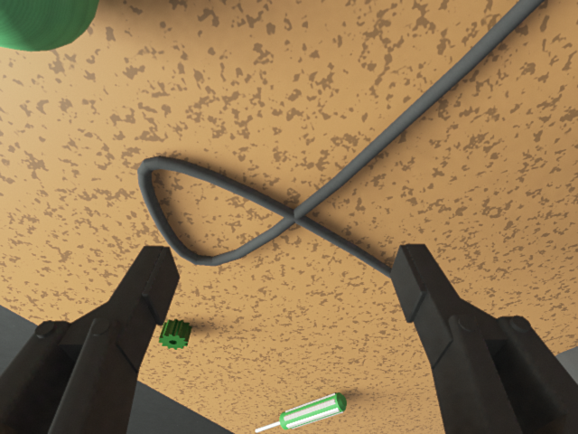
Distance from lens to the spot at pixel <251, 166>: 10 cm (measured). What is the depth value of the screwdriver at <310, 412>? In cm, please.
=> 21.4 cm
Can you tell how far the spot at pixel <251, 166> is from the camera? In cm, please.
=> 10 cm
